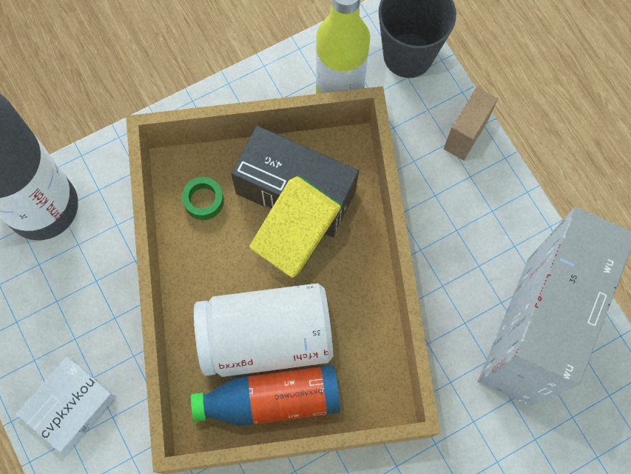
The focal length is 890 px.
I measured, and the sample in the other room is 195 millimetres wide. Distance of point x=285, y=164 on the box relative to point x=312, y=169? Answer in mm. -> 31 millimetres
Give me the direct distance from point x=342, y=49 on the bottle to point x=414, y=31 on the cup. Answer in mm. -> The distance is about 204 millimetres.
